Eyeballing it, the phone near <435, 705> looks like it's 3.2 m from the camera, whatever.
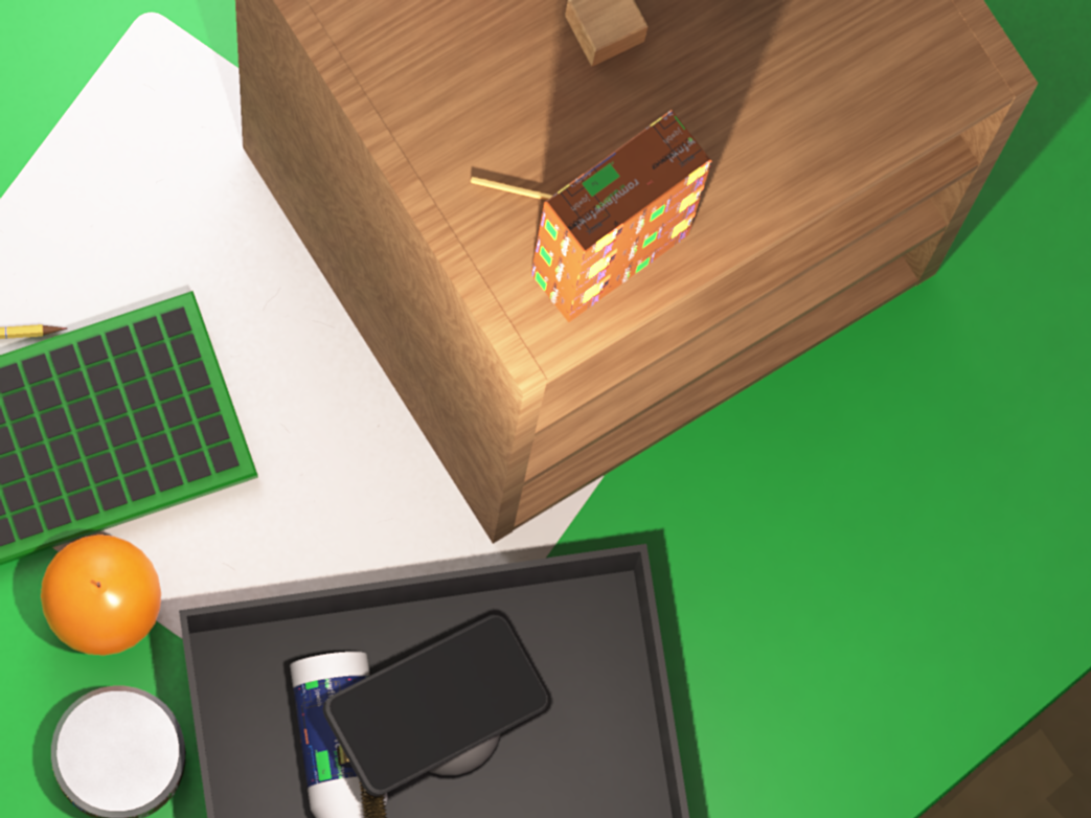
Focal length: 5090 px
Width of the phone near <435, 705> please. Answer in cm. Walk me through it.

Distance ≈ 321.2 cm
Edge pixels: (410, 656), (461, 753)
Size in pixels = √((461 - 410)² + (753 - 656)²) = 110 px
True size = distance · size in pixels / focal length = 321.2 · 110 / 5090 = 6.9 cm
